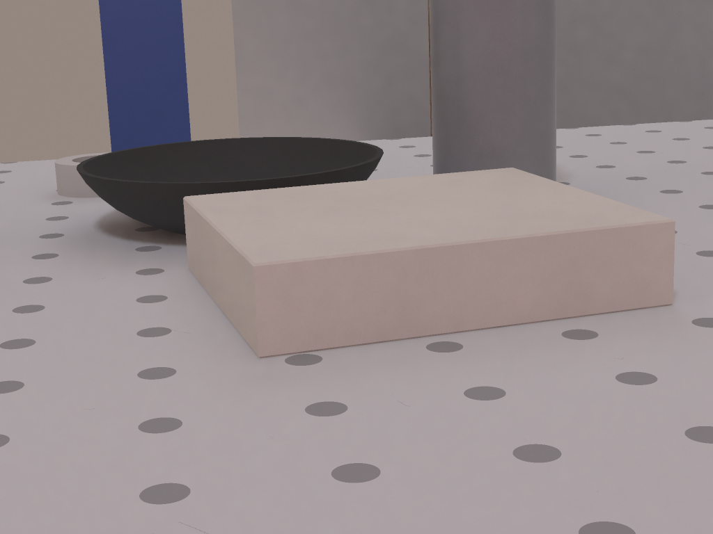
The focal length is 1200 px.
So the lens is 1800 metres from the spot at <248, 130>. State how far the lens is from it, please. 1800 metres can't be right. It looks like about 6.007 metres.
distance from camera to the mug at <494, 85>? About 0.595 metres from the camera.
